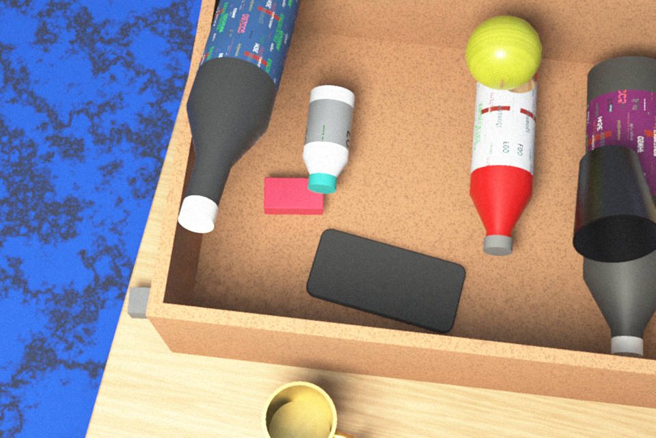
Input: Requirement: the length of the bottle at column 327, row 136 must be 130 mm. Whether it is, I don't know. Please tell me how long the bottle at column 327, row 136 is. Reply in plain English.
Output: Along its longest axis, the bottle at column 327, row 136 measures 114 mm.
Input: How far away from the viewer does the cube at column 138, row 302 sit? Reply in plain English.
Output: The depth of the cube at column 138, row 302 is 939 mm.
